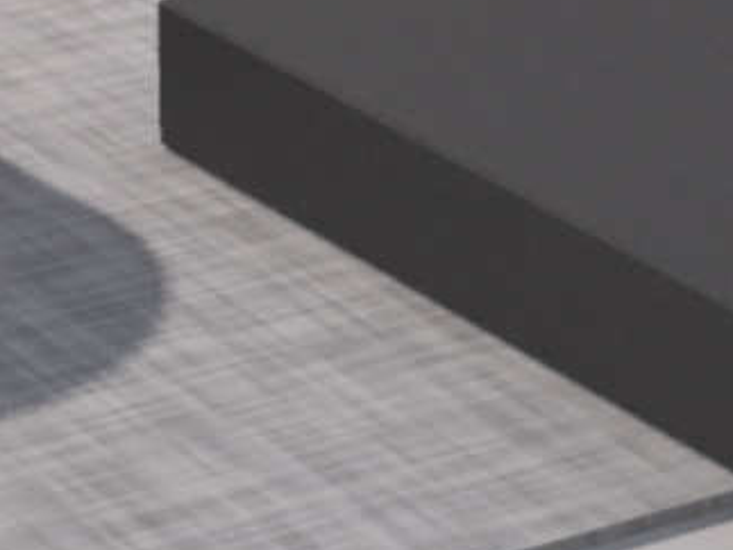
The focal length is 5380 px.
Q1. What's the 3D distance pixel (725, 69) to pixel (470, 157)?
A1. 48 millimetres

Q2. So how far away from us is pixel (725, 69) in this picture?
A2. 746 millimetres

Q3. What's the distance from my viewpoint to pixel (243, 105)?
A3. 759 millimetres

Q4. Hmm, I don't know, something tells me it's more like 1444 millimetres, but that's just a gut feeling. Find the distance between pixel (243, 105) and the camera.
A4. 759 millimetres

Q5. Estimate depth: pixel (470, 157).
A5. 716 millimetres

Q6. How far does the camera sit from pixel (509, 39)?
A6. 757 millimetres

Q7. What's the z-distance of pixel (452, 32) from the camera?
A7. 759 millimetres

